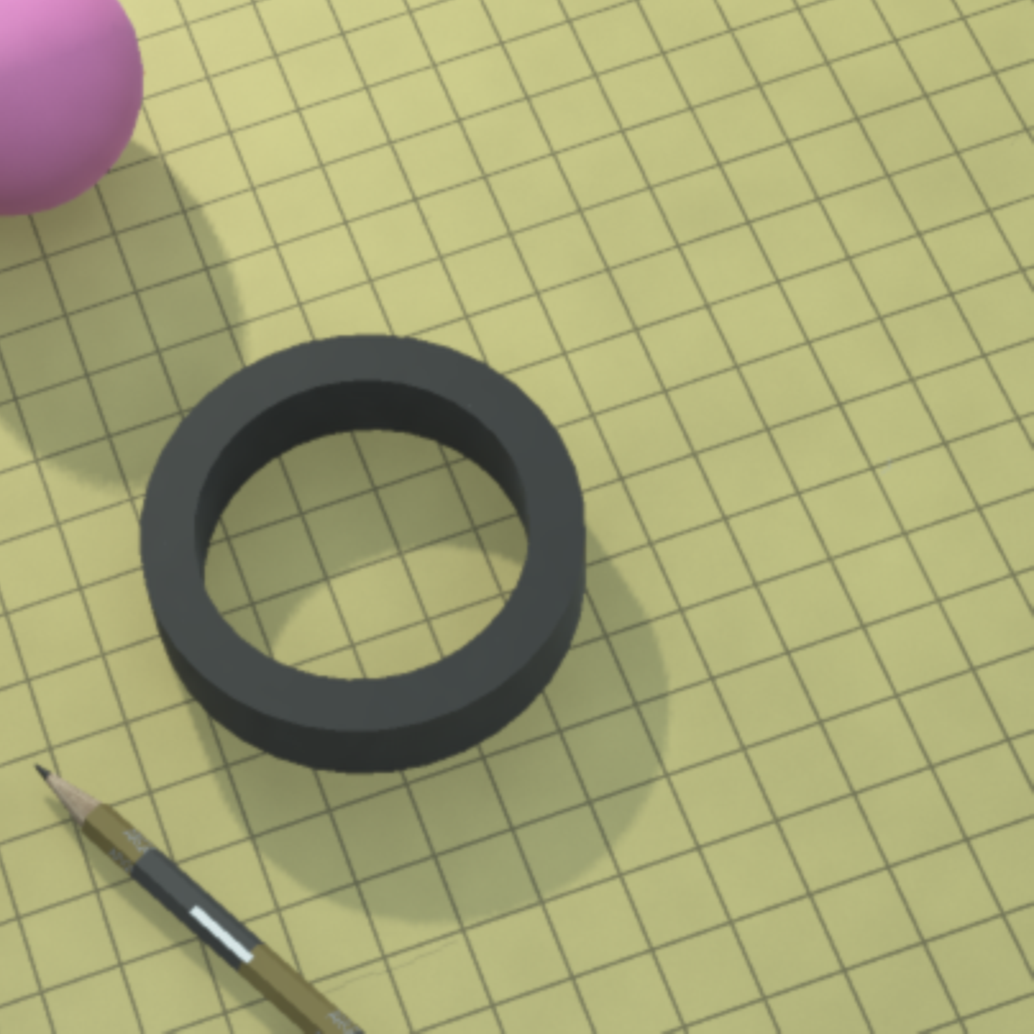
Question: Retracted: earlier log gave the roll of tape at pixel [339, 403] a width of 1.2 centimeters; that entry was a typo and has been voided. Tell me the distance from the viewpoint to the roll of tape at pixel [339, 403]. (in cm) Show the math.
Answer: Actual size ≈ 9.9 cm
Endpoints: (150, 597), (582, 510)
Size in pixels = √((582 − 150)² + (597 − 510)²) = 441 px
Focal length ≈ 3130 px
Depth = focal length × actual size ÷ size in pixels = 3130 × 9.9 ÷ 441 = 70.3 cm
